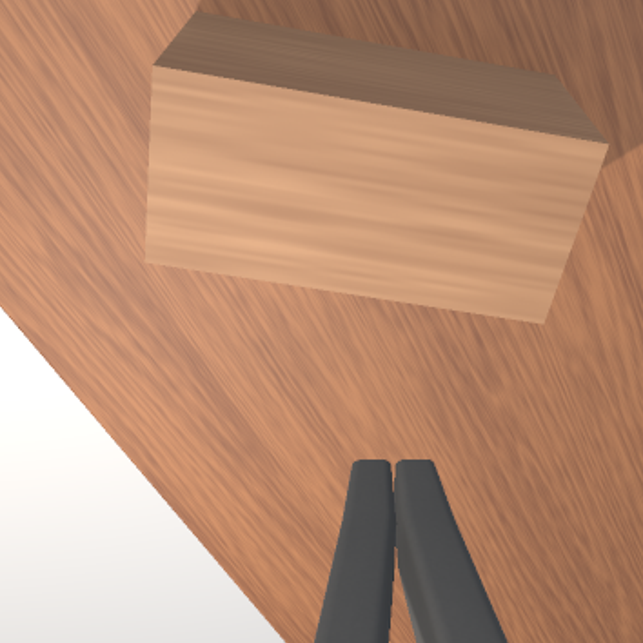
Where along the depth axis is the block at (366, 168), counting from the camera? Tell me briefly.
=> 8.4 inches or so.
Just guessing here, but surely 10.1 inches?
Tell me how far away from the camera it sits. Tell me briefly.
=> About 8.4 inches.
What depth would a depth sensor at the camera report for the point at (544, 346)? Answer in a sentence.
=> Its depth is about 12.5 inches.
